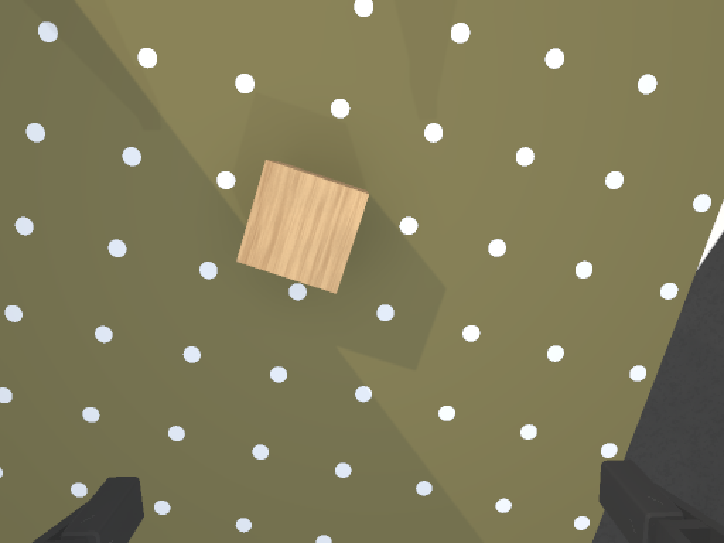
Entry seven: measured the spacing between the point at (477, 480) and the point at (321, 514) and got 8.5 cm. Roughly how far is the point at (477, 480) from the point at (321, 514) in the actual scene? 8.5 cm.
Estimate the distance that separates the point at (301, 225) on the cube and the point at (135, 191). Roughly 9.3 cm.
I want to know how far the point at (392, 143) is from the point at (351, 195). Roughly 5.1 cm.
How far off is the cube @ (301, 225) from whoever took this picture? Roughly 19.6 cm.
